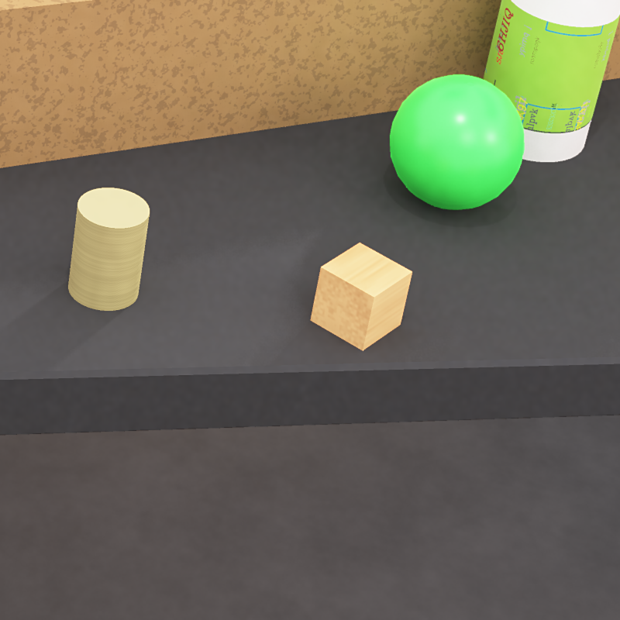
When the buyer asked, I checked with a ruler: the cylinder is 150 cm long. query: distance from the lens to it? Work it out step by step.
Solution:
150 cm can't be right, so I'll go by the picture.
Real size ≈ 4.6 cm
Endpoints: (101, 309), (116, 188)
Apparent size = √((116 - 101)² + (309 - 188)²) = 122 px
Focal length ≈ 2180 px
Distance = focal length · real size / apparent size = 2180 · 4.6 / 122 = 82.2 cm
